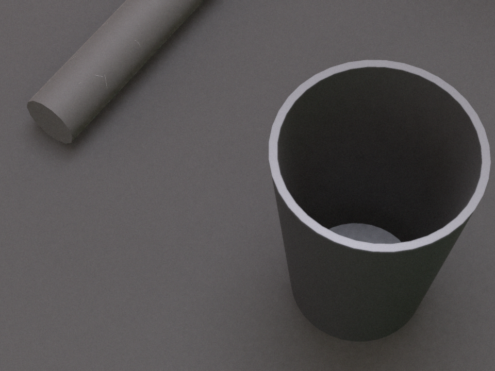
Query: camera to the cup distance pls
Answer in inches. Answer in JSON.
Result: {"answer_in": 24.2}
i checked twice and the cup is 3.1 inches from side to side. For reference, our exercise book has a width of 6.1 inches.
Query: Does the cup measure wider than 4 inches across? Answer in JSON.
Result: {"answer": false}
